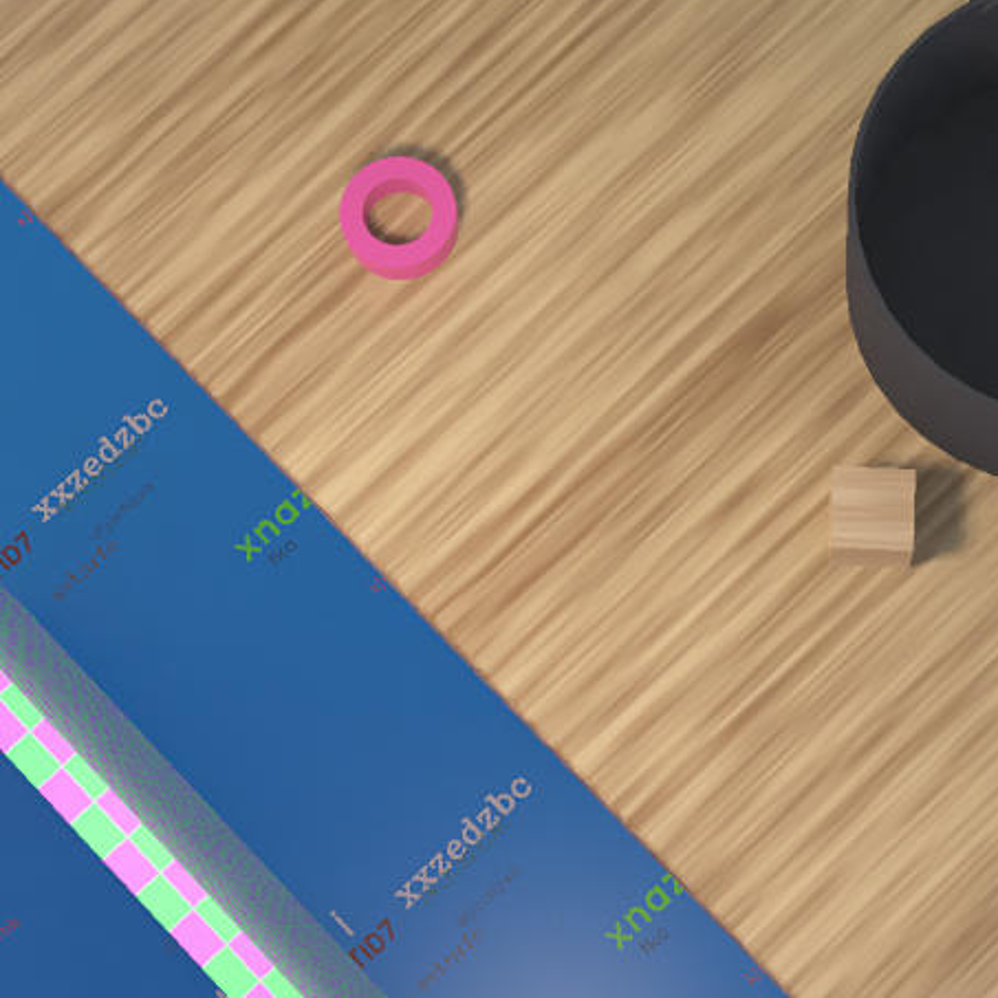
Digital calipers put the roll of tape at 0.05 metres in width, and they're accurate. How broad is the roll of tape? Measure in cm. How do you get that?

Real size = 5.0 cm (as stated)
No estimate is needed, so the answer is 5.0 cm.
